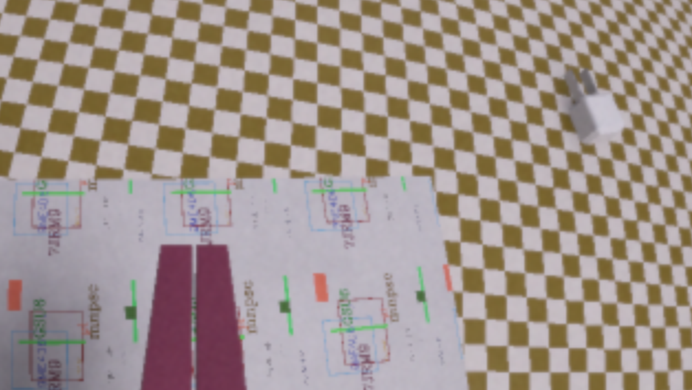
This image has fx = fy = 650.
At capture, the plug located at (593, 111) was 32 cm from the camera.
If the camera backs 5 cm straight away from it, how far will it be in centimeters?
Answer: That comes to 37 cm.
